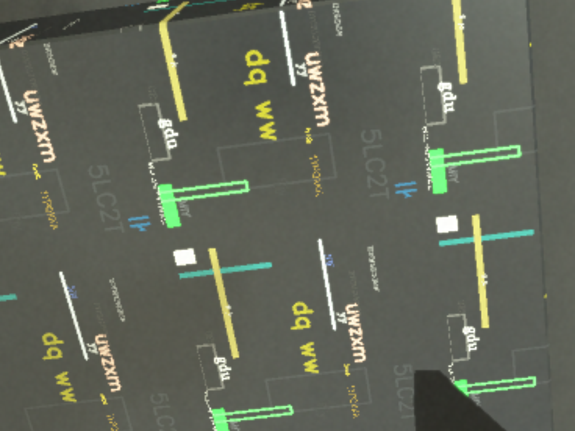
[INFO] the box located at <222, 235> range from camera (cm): 18.5
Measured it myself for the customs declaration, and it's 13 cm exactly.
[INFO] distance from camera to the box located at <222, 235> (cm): 13
